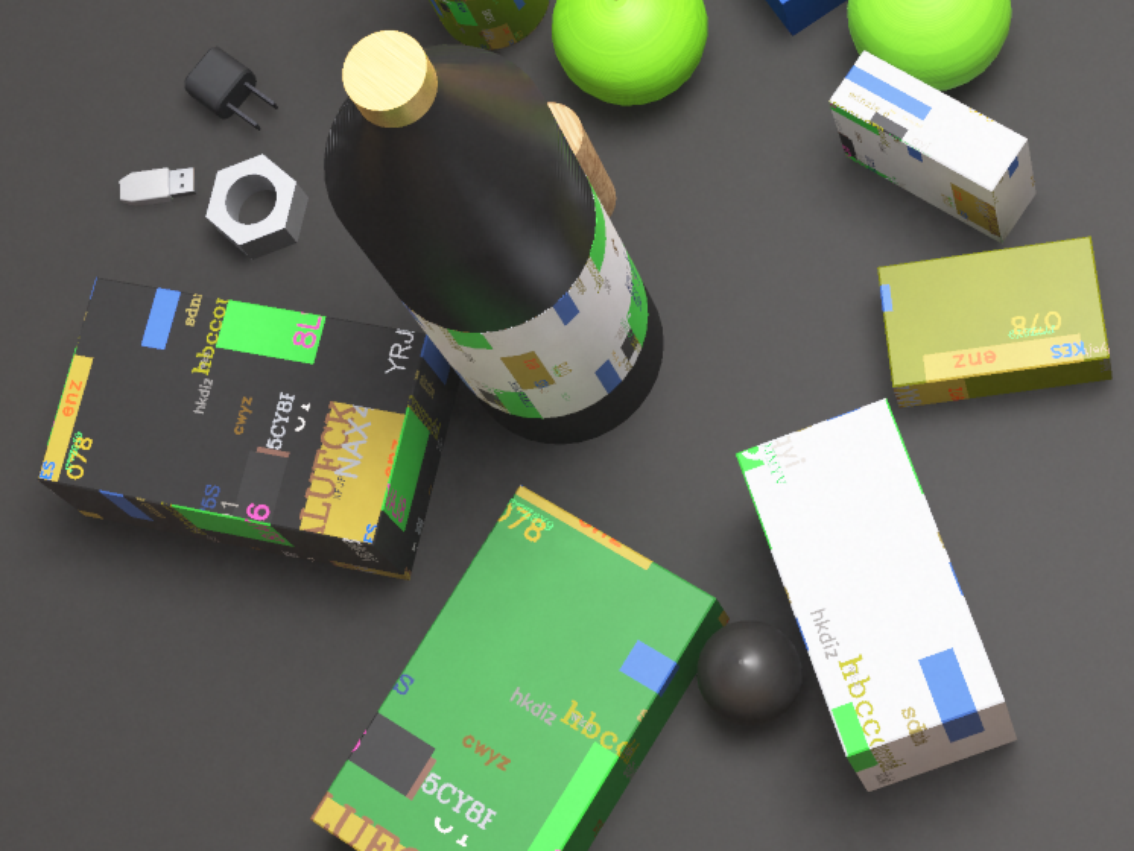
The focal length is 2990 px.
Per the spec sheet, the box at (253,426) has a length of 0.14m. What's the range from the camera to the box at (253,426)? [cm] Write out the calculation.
Real size = 14.0 cm (your figure)
Edge pixels: (64, 386), (438, 461)
Size in the image = √((438 - 64)² + (461 - 386)²) = 381 px
Distance from the camera = focal length × real size / size in the image = 2990 × 14.0 / 381 = 109.9 cm
